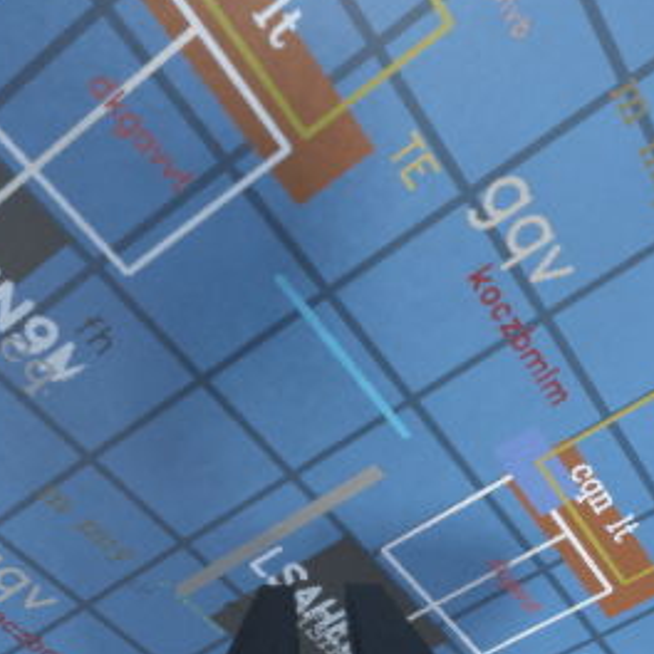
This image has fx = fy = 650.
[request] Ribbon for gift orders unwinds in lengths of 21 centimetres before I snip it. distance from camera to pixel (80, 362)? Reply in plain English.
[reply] The scene depth at pixel (80, 362) is 13.6 centimetres.
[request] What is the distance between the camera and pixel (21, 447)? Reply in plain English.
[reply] The z-distance from the camera to pixel (21, 447) is 14.3 centimetres.
